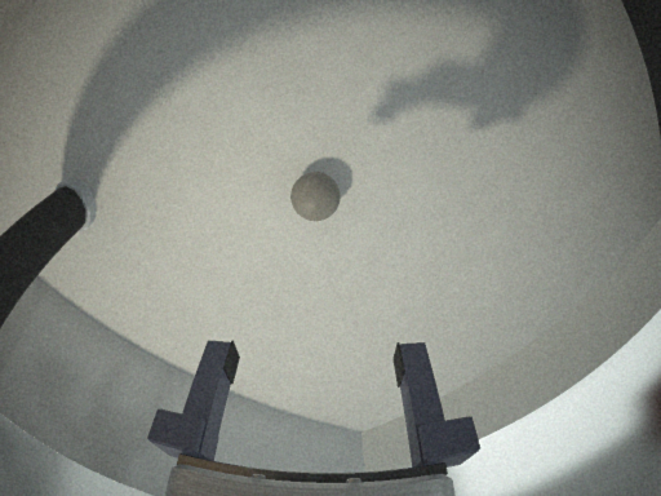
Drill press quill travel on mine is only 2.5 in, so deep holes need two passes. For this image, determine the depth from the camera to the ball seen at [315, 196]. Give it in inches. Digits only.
11.5
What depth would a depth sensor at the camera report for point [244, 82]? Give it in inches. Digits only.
10.5
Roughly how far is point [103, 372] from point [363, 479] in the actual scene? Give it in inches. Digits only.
25.4
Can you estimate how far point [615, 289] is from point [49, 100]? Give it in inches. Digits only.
120
